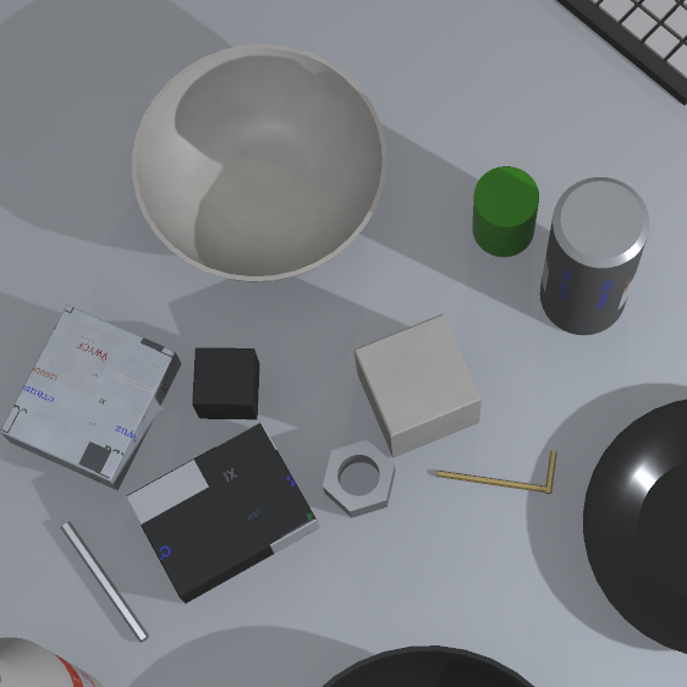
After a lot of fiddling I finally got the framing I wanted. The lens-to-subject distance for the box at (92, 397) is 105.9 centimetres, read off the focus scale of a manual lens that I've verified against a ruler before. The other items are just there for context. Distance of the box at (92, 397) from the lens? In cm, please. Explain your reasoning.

Depth = 105.9 cm (from the question)
There's nothing to calculate: the depth is 105.9 cm.
